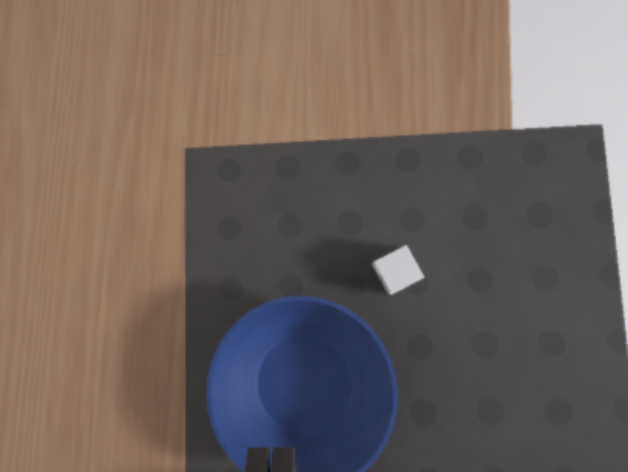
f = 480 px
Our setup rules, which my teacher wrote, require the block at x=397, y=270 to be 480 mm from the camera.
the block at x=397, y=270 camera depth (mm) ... 345
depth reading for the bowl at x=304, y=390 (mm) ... 361
